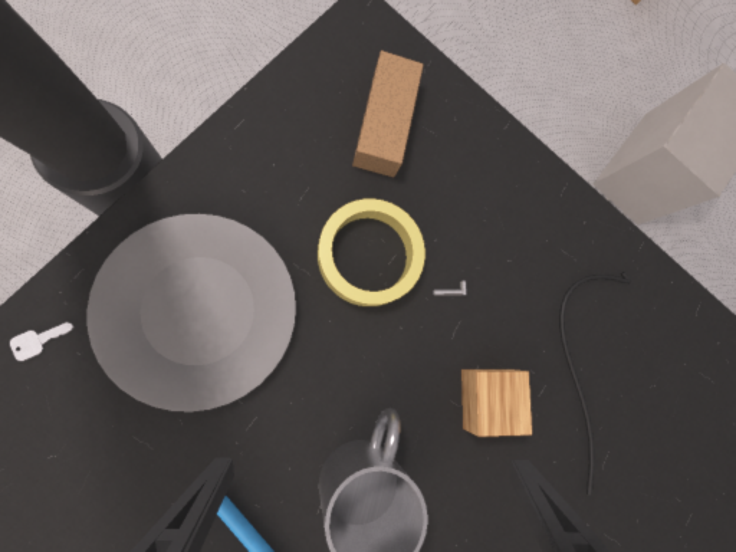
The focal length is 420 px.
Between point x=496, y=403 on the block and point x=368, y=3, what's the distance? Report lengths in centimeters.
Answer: 42.8 cm
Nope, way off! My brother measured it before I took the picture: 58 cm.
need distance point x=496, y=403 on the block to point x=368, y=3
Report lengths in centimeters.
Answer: 58 cm
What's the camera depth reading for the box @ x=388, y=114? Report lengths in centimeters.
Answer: 54.3 cm
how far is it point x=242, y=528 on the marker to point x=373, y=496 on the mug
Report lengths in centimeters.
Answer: 15.1 cm
